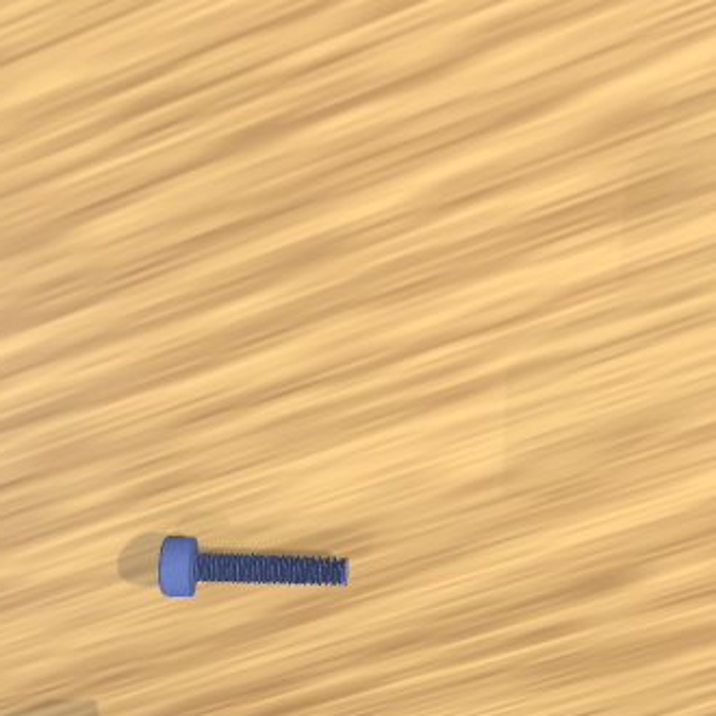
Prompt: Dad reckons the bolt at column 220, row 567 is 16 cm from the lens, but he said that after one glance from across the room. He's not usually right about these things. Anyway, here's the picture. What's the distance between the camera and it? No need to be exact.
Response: About 18 cm

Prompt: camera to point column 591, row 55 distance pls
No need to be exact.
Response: About 16 cm

